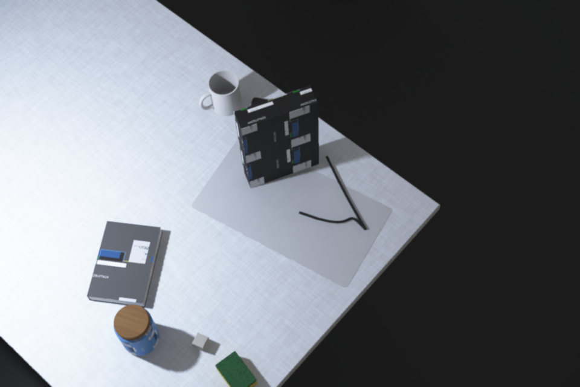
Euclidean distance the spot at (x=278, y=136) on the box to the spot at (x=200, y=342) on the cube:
0.52m
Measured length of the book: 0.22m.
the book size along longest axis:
0.22m
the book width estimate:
0.15m
